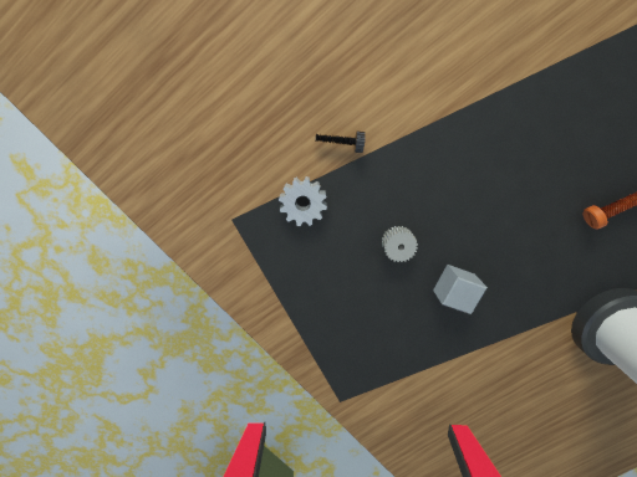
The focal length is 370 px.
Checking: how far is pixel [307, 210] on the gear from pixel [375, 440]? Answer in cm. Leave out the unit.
32.8

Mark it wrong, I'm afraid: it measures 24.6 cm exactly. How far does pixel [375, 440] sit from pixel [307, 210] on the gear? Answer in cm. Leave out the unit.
24.6

